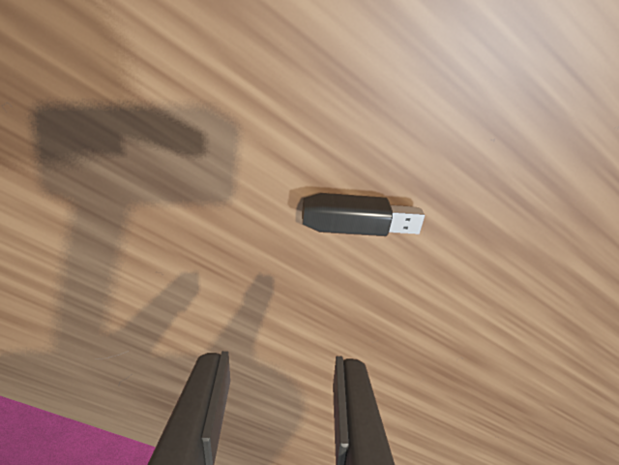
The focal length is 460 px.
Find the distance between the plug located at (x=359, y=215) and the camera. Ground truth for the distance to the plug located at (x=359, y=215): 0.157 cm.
It looks closer to 0.157m, so I'd double-check that 0.157 cm.

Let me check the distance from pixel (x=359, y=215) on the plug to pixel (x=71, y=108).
About 0.098m

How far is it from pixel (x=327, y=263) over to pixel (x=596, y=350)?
About 0.144m

